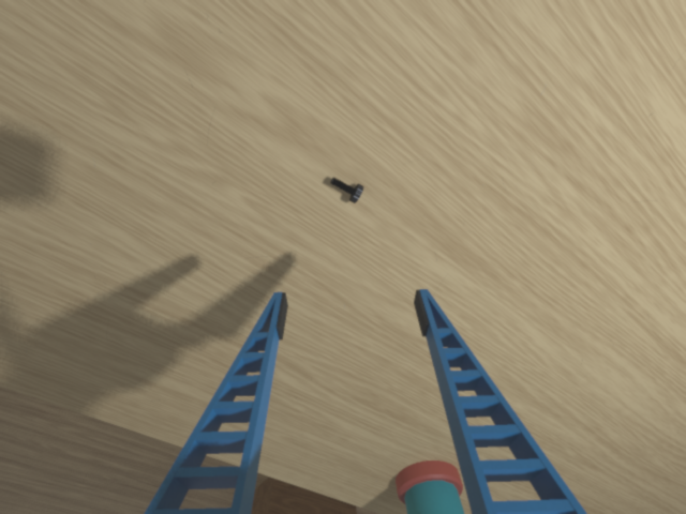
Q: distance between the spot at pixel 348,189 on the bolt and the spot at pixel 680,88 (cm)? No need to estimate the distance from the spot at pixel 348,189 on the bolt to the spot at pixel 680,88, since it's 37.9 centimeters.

37.9 centimeters

